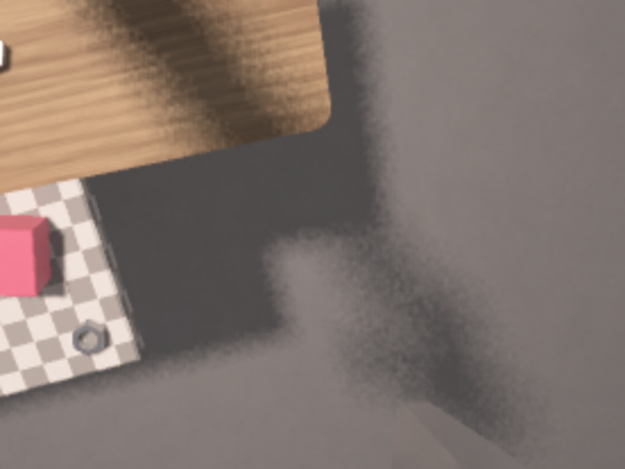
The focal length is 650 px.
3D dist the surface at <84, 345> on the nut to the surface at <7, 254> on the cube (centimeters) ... 8.5
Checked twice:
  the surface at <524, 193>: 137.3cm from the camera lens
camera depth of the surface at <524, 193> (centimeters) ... 137.3
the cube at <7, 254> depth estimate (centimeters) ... 33.2
